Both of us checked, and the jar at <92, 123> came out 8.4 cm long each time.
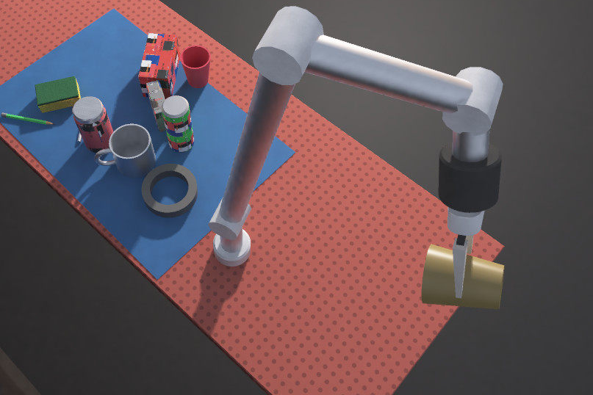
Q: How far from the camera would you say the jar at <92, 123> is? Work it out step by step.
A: True span = 8.4 cm (as stated)
Opposite edges: (83, 97), (102, 149)
Apparent span = √((102 - 83)² + (149 - 97)²) = 55 px
Focal length ≈ 610 px
Depth = focal length × true span / apparent span = 610 × 8.4 / 55 = 93.2 cm
